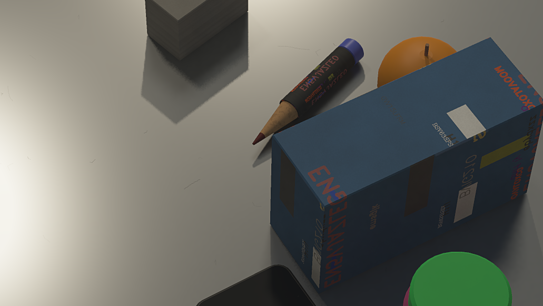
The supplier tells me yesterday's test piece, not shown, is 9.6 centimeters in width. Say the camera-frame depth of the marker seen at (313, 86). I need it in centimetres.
118.6 centimeters
